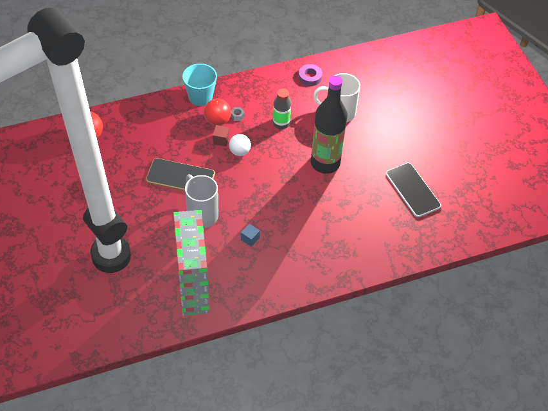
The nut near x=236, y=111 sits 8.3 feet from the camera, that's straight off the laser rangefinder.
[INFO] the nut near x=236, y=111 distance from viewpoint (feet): 8.3
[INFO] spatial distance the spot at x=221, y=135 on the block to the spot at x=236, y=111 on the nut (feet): 0.4
